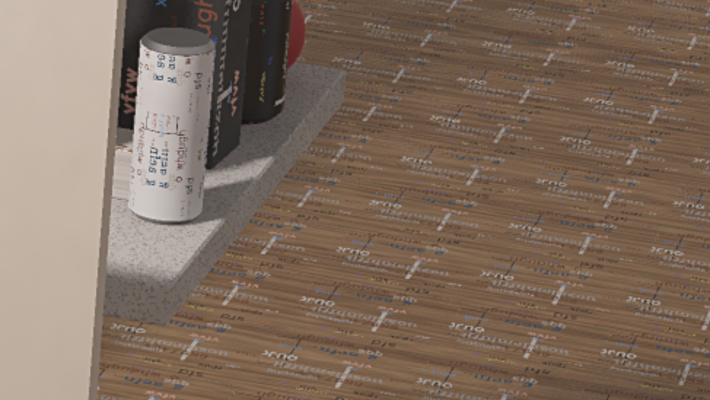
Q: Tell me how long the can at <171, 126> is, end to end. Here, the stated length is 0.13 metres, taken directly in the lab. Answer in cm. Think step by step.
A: Real size: about 13.0 cm (from the question)
So the length is 13.0 cm.
